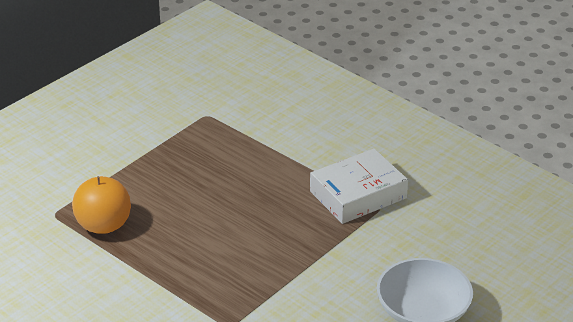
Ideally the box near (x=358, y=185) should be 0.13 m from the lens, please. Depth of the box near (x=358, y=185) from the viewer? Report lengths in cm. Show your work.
Actual size ~ 9.4 cm
Opposite edges: (319, 200), (397, 169)
Size in the image = sqrt((397 - 319)**2 + (200 - 169)**2) = 84 px
Focal length ~ 1310 px
Depth = focal length * actual size / size in the image = 1310 * 9.4 / 84 = 146.6 cm
